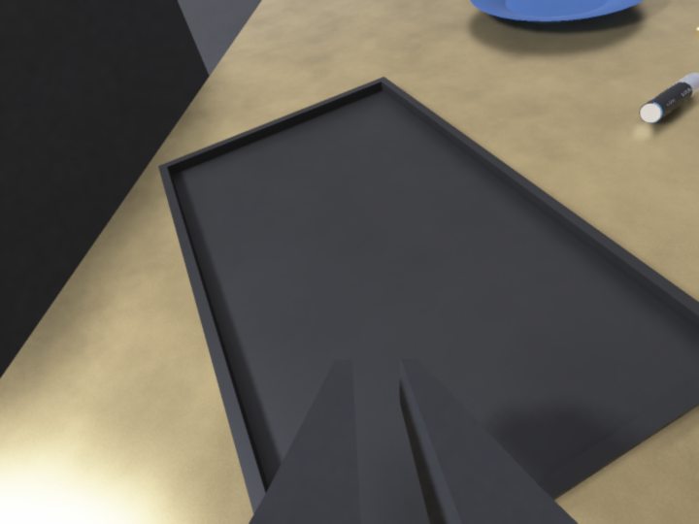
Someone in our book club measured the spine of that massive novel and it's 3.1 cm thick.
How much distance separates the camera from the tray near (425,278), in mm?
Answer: The camera is 221 mm from the tray near (425,278).
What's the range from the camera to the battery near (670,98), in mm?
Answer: I'd say 271 mm.
